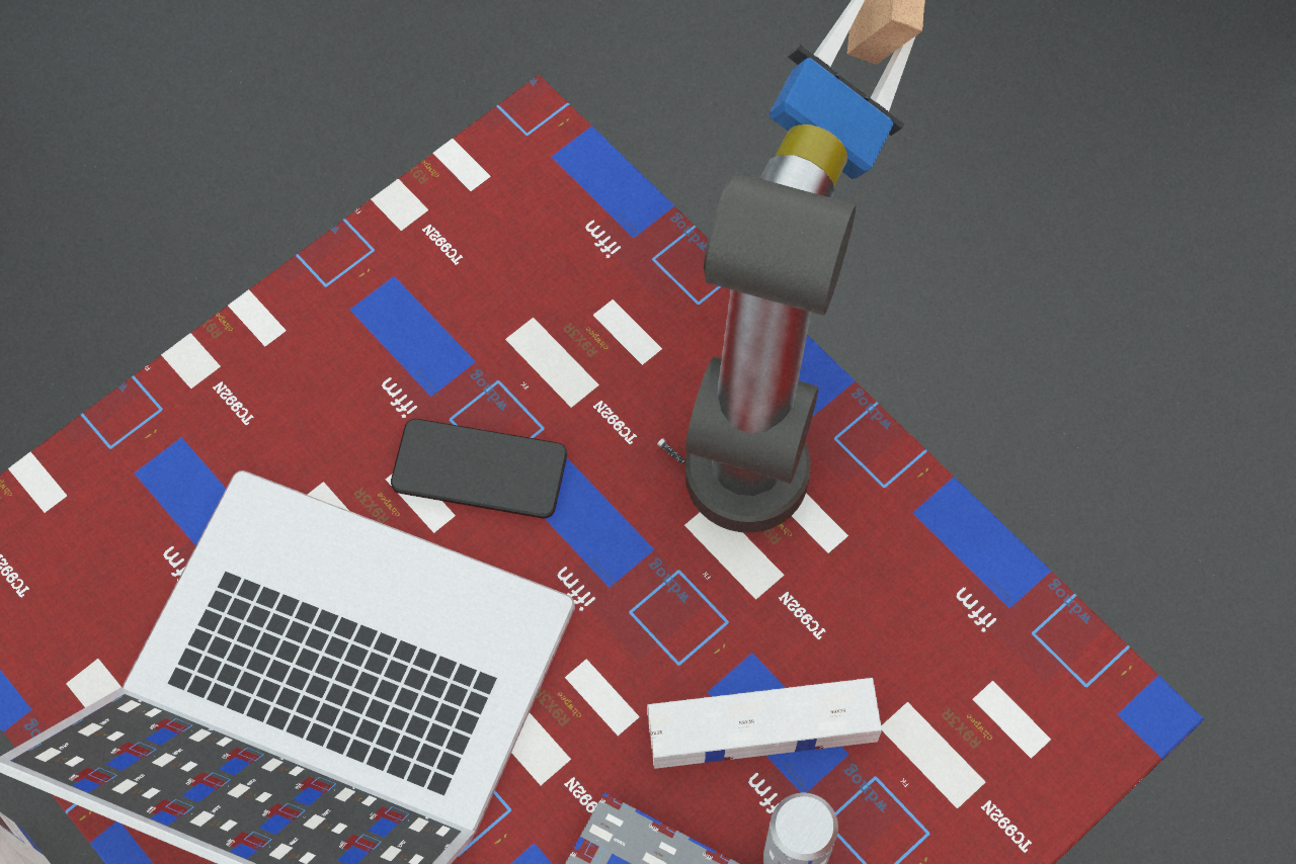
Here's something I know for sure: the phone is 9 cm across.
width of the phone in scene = 9 cm.
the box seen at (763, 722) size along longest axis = 24 cm.
